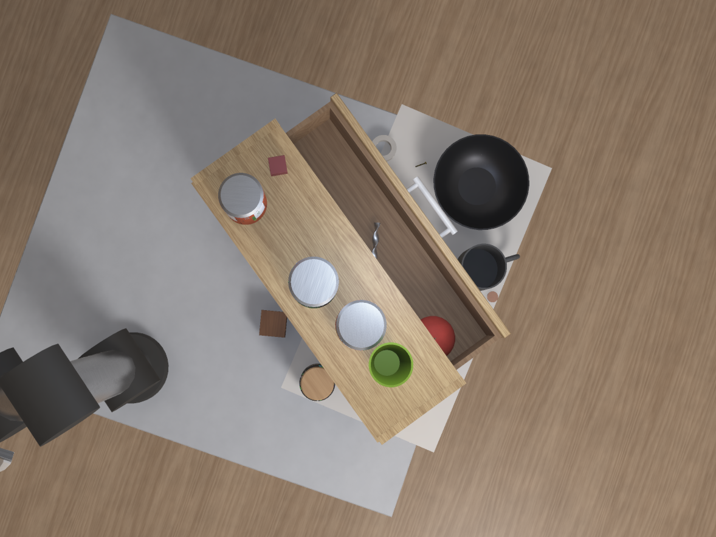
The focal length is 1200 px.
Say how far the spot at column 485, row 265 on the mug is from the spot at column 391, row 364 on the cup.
I get 0.65 meters.
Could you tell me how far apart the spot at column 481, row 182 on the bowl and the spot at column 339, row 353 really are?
Roughly 0.73 meters in a straight line.
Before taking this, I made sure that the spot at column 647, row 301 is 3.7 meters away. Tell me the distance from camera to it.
3.7 meters.
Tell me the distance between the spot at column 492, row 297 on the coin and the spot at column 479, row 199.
I get 0.22 meters.
